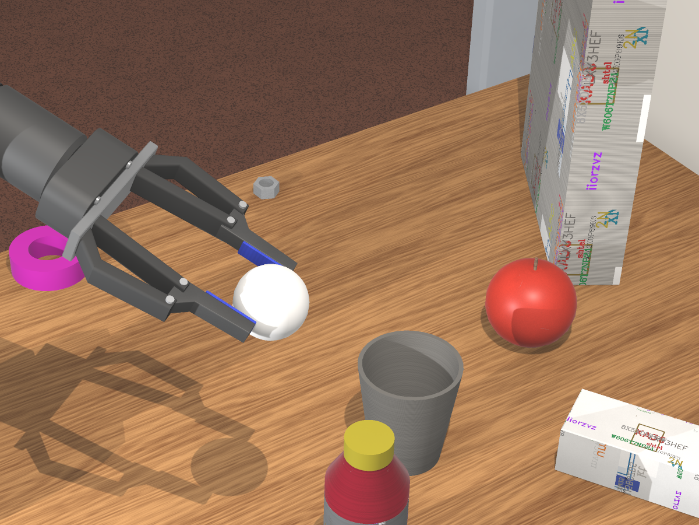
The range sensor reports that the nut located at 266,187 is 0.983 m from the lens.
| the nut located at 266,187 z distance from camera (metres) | 0.983 |
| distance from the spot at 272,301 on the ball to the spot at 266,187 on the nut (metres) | 0.358 |
